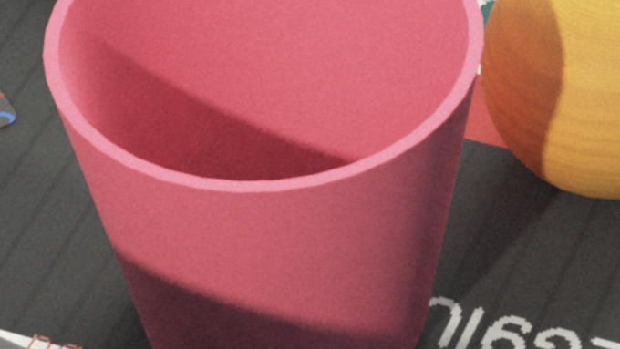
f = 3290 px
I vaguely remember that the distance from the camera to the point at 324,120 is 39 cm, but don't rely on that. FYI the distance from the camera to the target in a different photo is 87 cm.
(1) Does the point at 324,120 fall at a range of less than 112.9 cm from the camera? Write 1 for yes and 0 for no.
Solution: 1
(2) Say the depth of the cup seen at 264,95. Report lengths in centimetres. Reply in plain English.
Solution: 74.5 cm.
